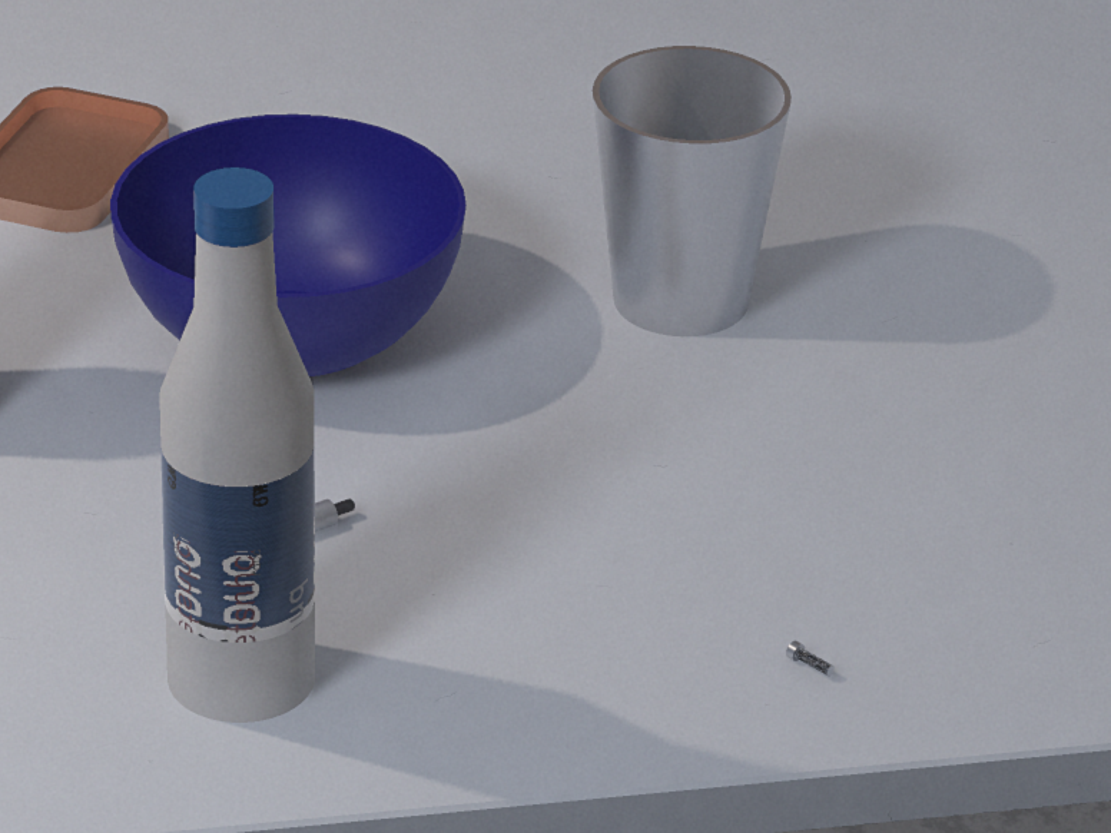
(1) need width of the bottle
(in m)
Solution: My estimate is 0.06 meters.
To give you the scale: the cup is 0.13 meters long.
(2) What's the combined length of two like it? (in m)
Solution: That would be 0.26 meters.
